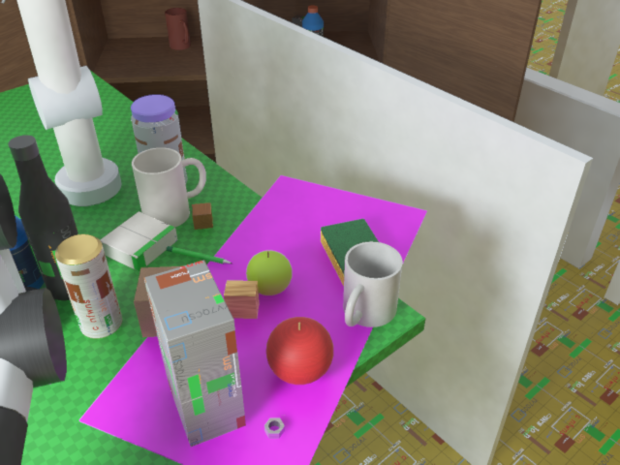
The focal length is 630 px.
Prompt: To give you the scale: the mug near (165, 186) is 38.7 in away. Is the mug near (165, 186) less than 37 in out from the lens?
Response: No

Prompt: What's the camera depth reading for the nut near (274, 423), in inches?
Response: 29.1 in from the camera.

